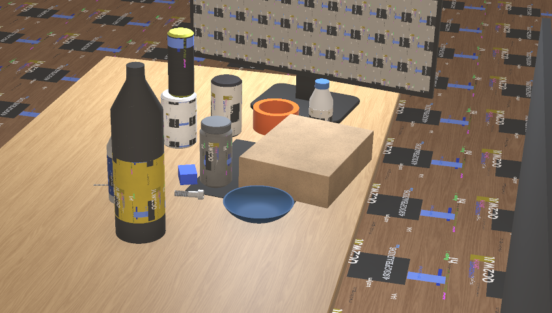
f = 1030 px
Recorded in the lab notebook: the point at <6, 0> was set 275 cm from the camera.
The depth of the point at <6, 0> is 275 cm.
